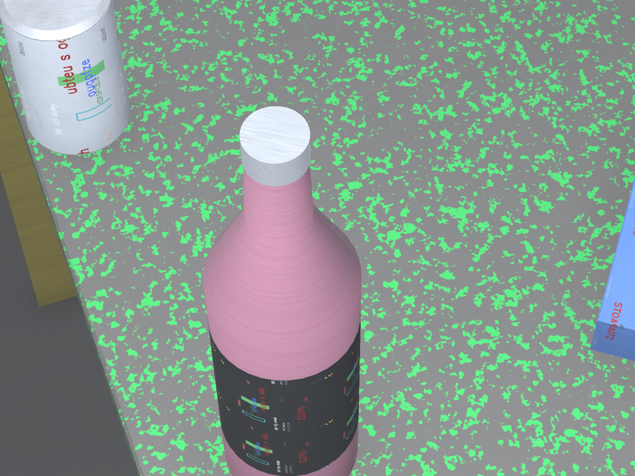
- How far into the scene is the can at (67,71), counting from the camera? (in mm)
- 1039 millimeters
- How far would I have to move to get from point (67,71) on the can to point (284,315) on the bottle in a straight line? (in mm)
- 288 millimeters
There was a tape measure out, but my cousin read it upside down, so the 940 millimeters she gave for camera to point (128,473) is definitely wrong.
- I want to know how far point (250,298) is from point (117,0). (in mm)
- 422 millimeters
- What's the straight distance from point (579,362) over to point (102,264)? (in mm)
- 291 millimeters
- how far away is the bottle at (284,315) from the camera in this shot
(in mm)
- 819 millimeters
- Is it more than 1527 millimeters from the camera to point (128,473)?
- Yes
